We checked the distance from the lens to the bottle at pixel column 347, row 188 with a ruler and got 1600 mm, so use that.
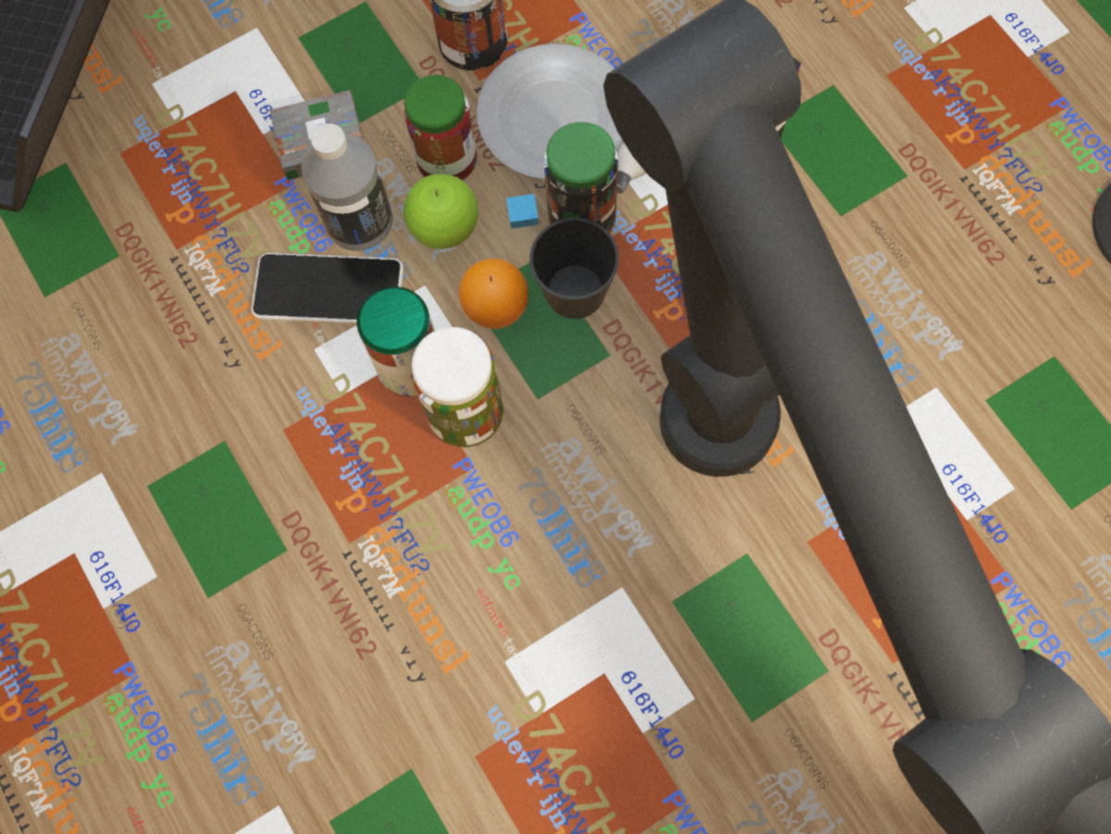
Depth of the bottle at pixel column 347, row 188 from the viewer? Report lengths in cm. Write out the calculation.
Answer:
Distance from the camera ≈ 160.0 cm, as given
So the depth is 160.0 cm.
